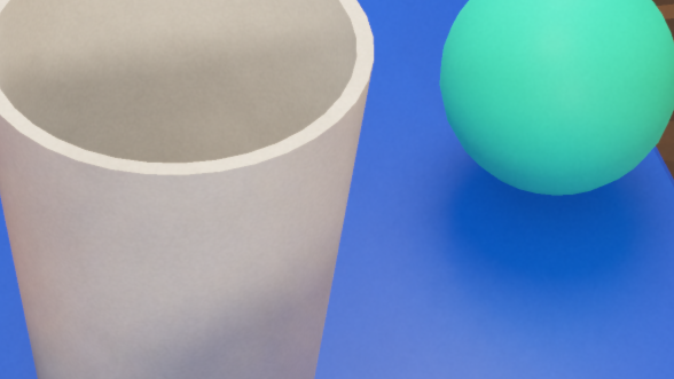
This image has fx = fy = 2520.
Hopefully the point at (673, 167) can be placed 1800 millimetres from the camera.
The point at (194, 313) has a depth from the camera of 449 millimetres.
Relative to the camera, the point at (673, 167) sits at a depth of 1739 millimetres.
